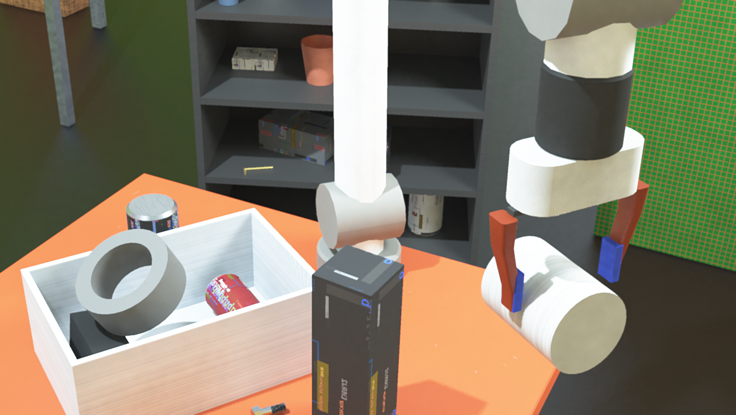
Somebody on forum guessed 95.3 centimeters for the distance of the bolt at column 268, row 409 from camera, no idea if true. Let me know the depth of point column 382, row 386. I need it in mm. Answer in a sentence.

The range from the camera to point column 382, row 386 is 1094 mm.

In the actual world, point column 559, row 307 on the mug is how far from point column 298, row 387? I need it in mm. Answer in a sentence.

The 3D distance between point column 559, row 307 on the mug and point column 298, row 387 comes to 454 mm.

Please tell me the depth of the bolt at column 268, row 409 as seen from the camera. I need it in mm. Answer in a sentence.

The bolt at column 268, row 409 has a depth from the camera of 1156 mm.

